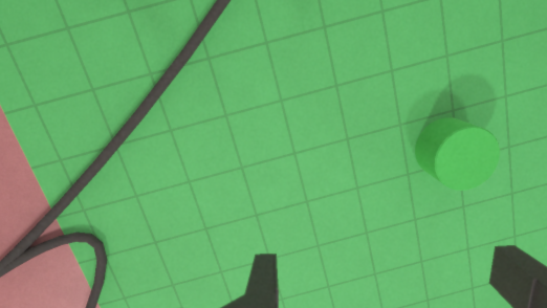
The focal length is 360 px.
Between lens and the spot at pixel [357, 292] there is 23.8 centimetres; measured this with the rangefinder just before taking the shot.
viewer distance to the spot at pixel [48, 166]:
19.9 centimetres
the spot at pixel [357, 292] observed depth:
23.8 centimetres
